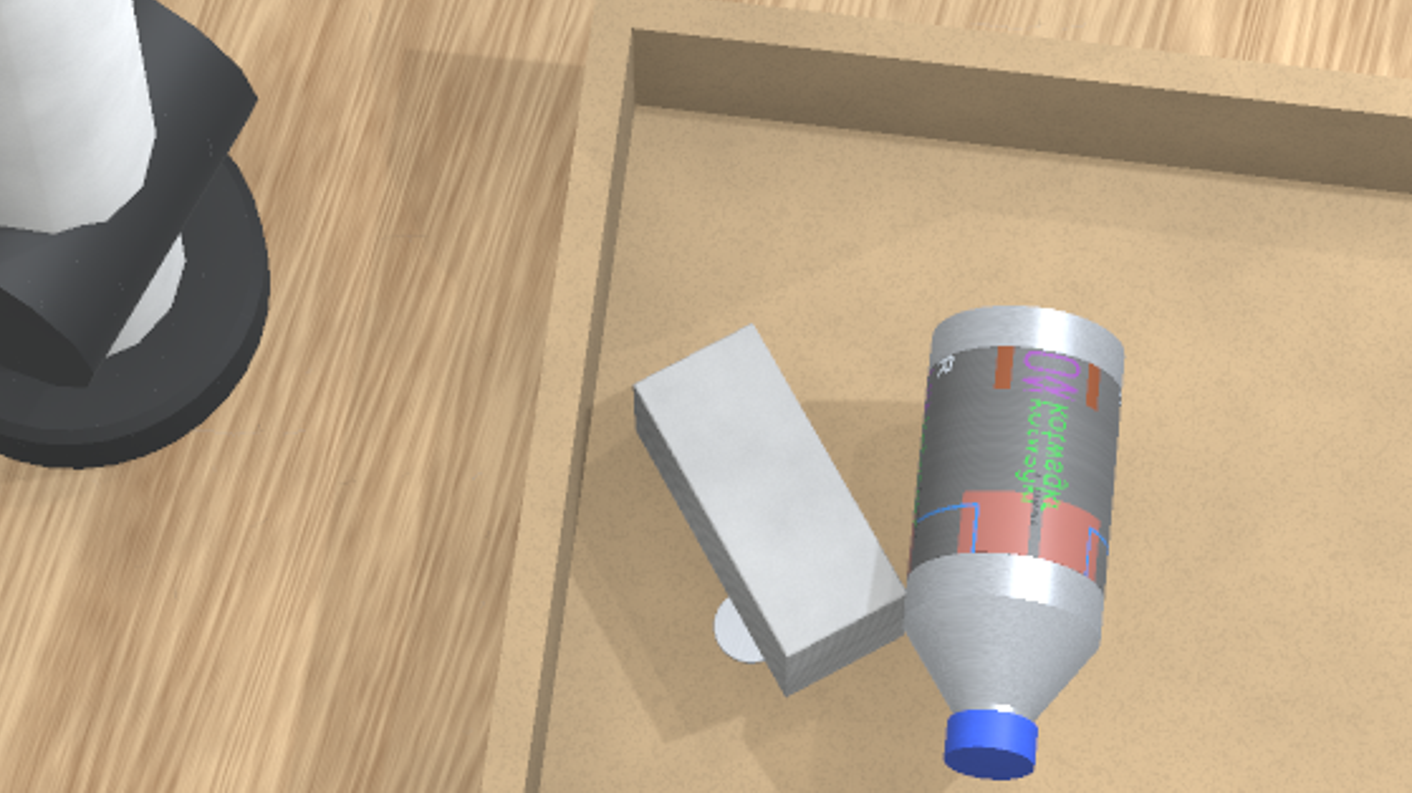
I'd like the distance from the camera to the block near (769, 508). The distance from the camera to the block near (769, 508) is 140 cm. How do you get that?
Distance ≈ 140.0 cm (as stated)
So the depth is 140.0 cm.
